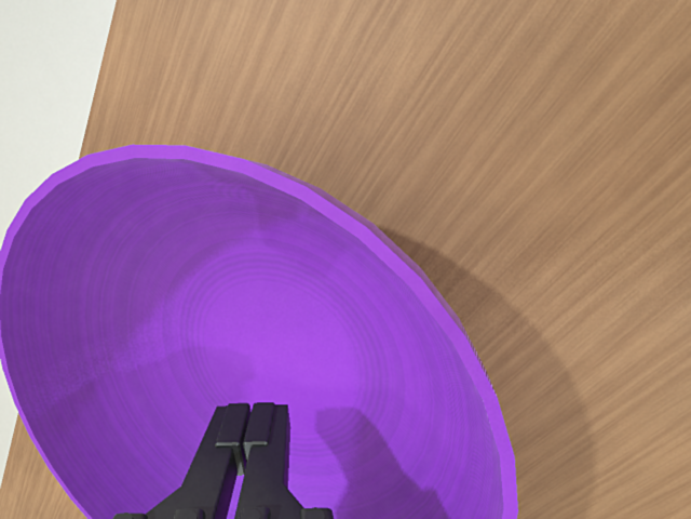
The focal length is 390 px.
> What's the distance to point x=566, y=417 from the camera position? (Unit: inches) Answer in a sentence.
It's roughly 5.2 inches from the lens.
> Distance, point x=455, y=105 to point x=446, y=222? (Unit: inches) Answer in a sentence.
They're about 1.3 inches apart.
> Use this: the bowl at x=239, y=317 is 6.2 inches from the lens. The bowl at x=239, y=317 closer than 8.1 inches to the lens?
Yes.
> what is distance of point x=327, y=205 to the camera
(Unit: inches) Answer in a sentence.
It's 3.2 inches away.
